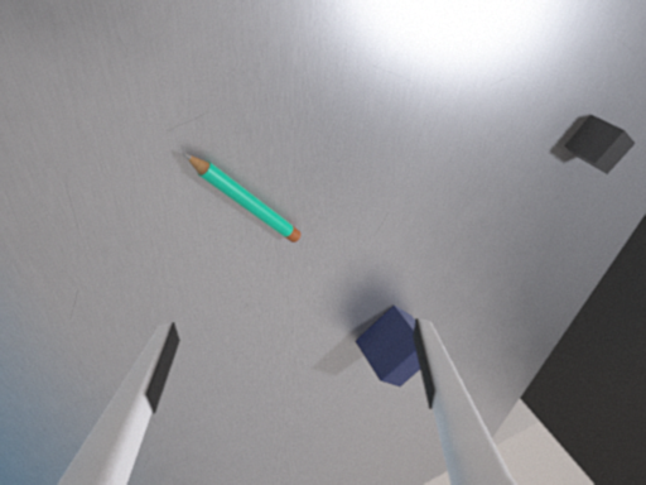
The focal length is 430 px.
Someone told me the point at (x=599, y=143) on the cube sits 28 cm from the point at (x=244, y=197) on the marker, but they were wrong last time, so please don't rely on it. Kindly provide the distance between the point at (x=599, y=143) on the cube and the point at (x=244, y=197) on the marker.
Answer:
38.5 cm
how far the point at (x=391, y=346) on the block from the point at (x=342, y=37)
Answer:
35.1 cm
